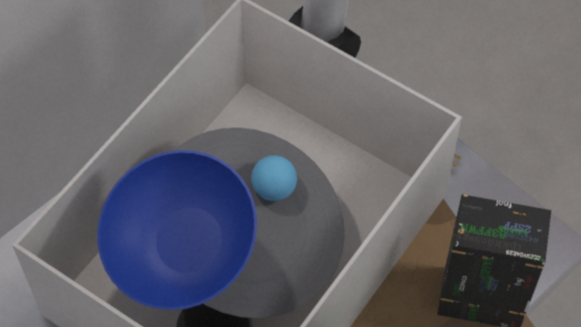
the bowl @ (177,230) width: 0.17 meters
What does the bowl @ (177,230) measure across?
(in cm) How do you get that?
Real span ≈ 17.0 cm (from the question)
So the width is 17.0 cm.
